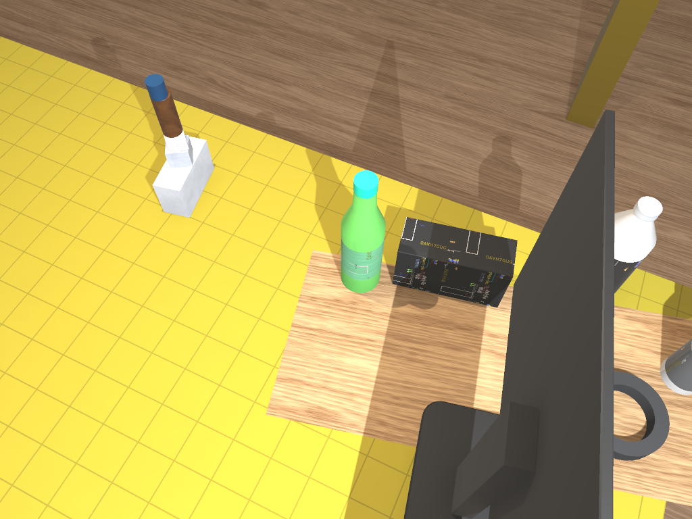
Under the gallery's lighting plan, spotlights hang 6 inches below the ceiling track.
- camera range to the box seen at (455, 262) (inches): 32
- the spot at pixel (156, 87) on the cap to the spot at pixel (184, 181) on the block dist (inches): 6
